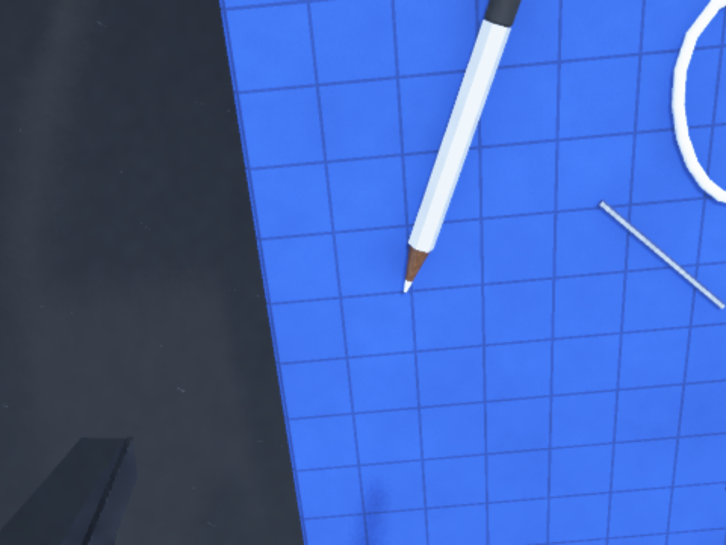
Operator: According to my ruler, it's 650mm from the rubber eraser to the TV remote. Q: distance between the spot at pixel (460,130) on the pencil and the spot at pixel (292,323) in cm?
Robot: 11.2 centimetres
